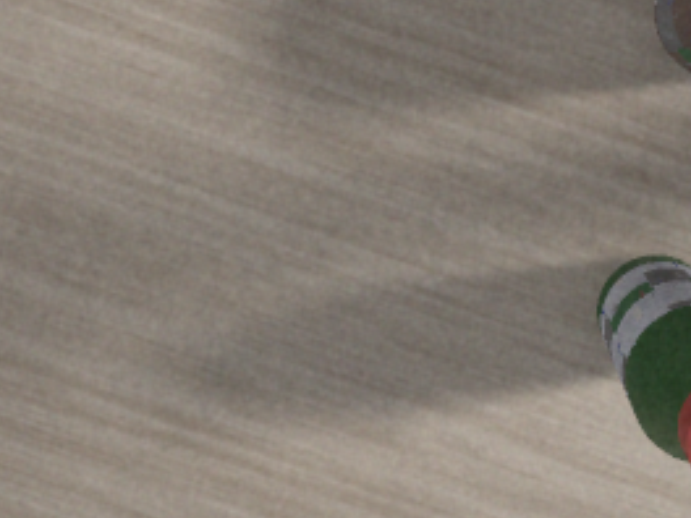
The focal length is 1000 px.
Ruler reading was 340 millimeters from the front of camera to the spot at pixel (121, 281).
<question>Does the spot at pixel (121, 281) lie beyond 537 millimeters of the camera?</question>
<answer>No</answer>
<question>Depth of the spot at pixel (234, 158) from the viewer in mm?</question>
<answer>327</answer>
